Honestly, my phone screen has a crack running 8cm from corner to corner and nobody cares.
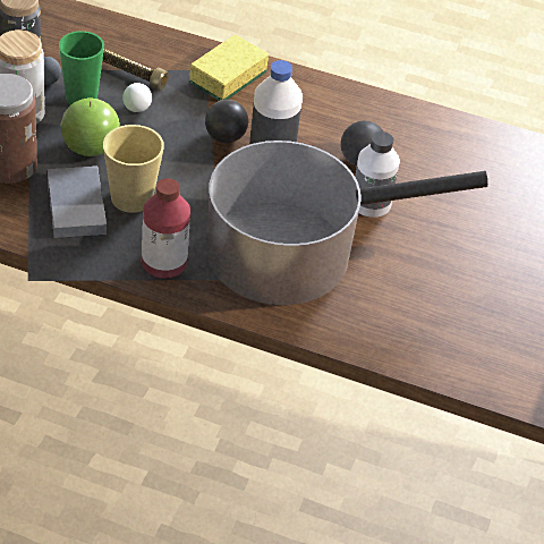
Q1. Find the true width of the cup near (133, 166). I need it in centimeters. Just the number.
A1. 7

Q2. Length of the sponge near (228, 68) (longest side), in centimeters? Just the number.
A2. 11

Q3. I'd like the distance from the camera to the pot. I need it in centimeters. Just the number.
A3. 225

